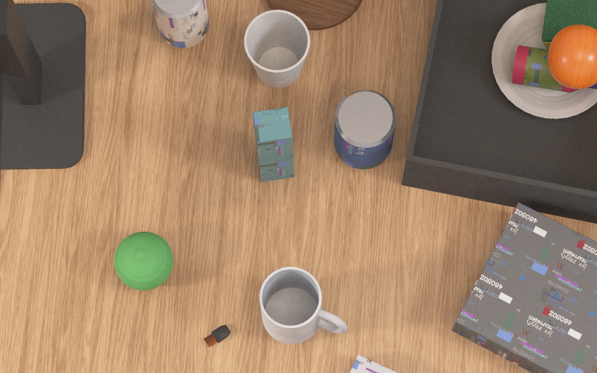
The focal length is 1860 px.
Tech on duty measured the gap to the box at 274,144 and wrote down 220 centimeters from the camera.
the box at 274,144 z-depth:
220 centimeters
